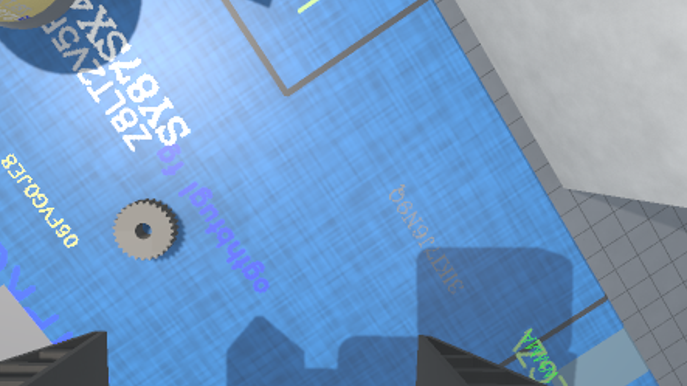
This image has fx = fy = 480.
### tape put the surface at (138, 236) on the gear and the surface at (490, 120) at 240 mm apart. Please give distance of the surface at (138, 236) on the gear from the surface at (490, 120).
240 mm

